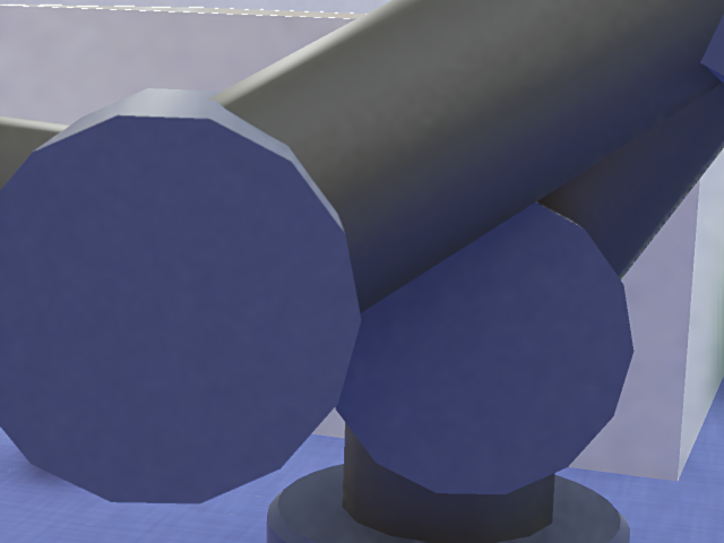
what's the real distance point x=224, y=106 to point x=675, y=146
0.173 meters

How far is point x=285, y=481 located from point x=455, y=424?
0.22 meters

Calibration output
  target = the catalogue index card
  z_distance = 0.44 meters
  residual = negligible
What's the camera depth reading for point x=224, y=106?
0.455 meters

